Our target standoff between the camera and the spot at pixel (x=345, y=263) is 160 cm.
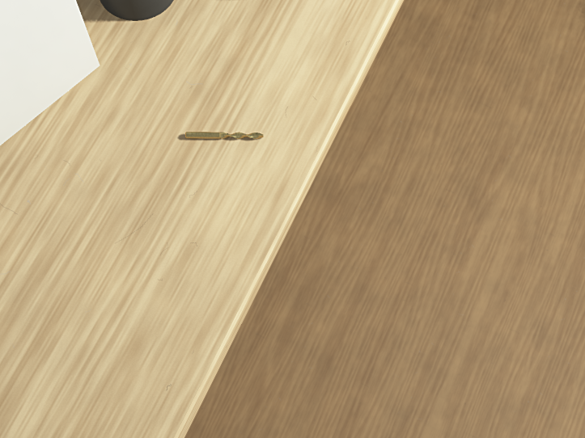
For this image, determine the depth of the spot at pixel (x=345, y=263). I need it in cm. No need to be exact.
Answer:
143 cm.
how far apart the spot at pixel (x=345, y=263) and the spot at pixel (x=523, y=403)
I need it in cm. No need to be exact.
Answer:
37 cm.
